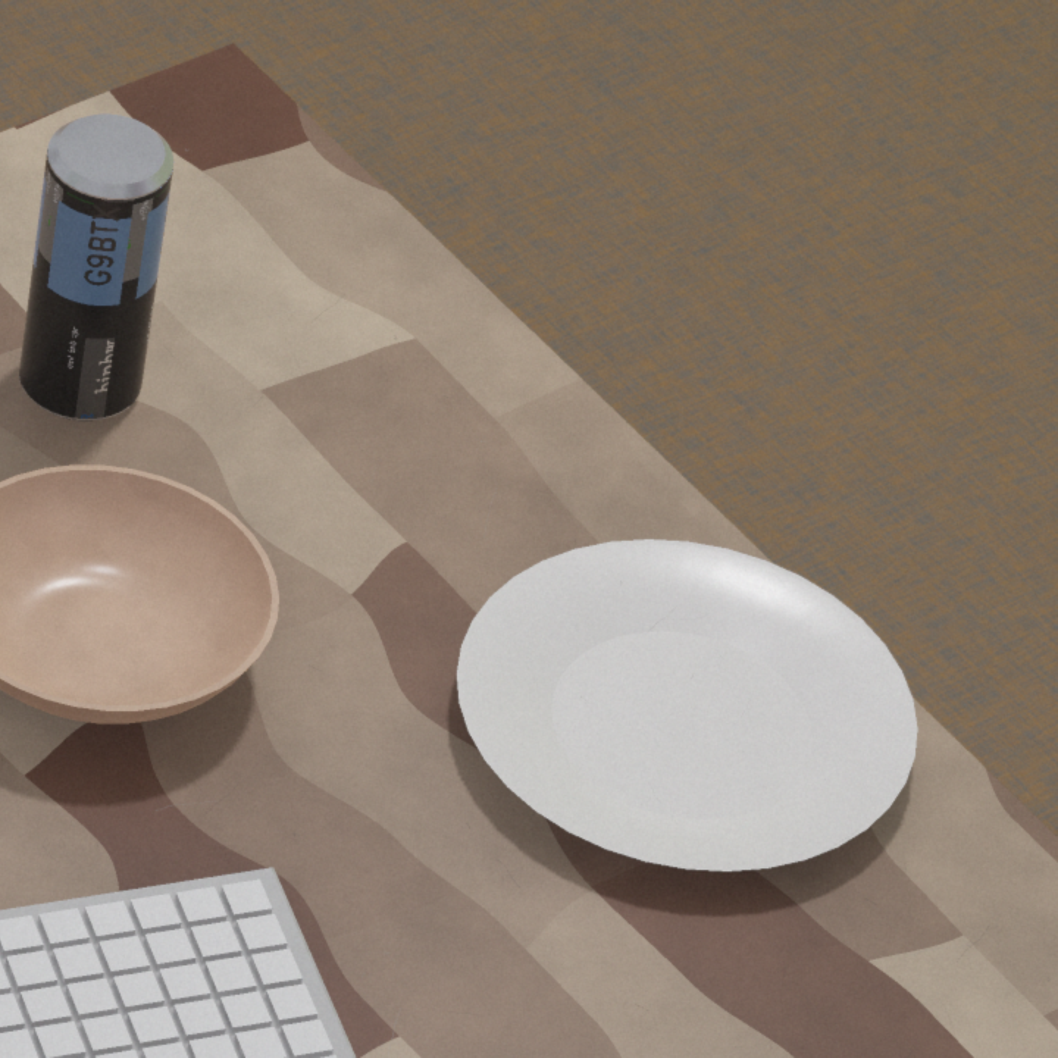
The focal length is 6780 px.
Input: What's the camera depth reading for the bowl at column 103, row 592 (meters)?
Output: 2.82 m
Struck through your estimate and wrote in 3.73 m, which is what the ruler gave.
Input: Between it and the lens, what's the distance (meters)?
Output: 3.73 m
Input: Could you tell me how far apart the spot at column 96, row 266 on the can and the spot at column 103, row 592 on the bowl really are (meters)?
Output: 0.18 m
